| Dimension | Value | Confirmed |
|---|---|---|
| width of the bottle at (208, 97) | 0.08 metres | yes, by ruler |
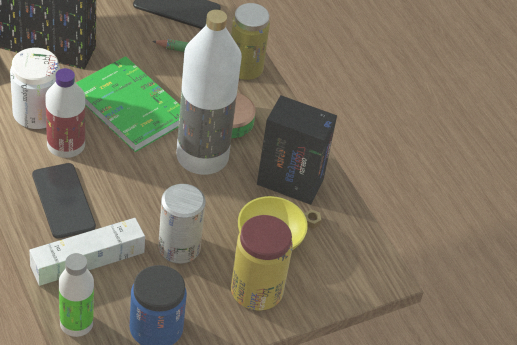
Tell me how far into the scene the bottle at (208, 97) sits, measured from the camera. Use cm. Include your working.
Actual span = 8.0 cm (given)
Edge pixels: (181, 88), (236, 95)
Apparent span = sqrt((236 - 181)^2 + (95 - 88)^2) = 55 px
Focal length: about 1290 px
Depth = focal length * actual span / apparent span = 1290 * 8.0 / 55 = 187.6 cm
